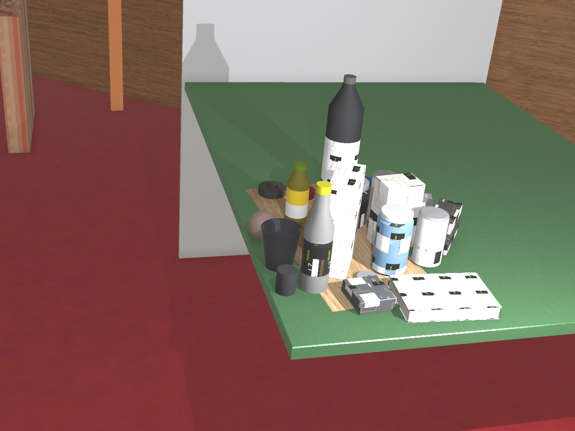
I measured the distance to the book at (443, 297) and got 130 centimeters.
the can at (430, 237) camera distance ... 140 centimeters
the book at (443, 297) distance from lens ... 130 centimeters
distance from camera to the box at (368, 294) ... 129 centimeters
